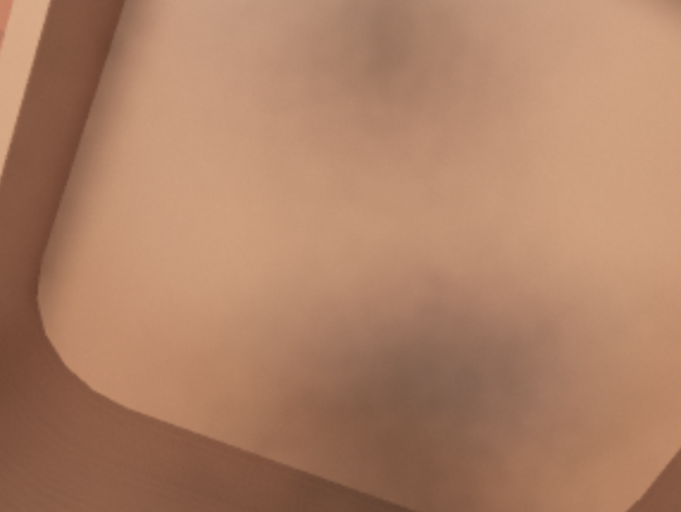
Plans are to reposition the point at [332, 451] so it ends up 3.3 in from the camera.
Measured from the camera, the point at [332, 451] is 11.4 in away.
